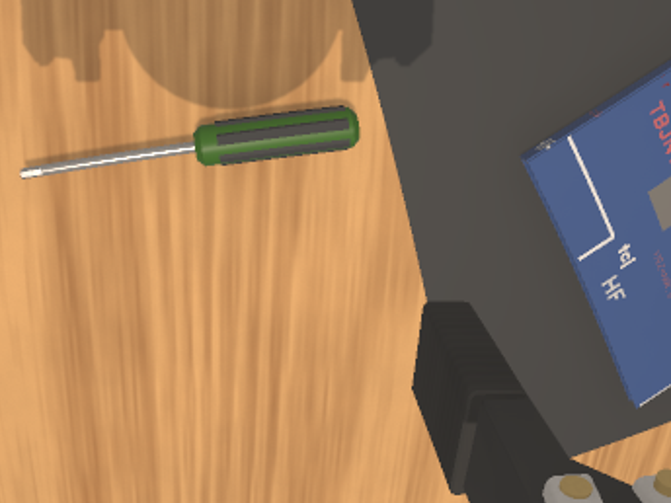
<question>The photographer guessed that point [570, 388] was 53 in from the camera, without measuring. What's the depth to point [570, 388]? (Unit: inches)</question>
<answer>16.6 in.</answer>
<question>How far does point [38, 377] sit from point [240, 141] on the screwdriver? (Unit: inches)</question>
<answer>6.4 in.</answer>
